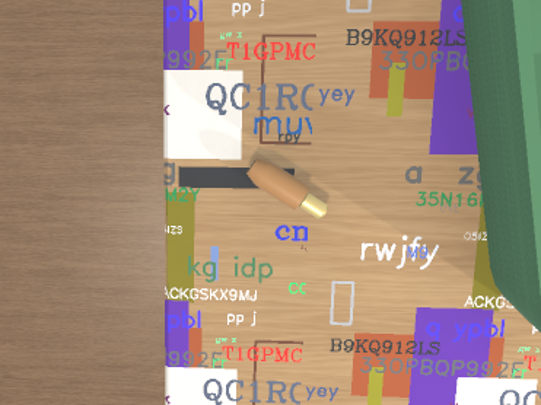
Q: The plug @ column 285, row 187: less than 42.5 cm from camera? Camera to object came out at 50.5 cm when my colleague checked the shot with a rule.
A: No.
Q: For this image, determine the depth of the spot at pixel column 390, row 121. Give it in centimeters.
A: That's 51.8 cm.
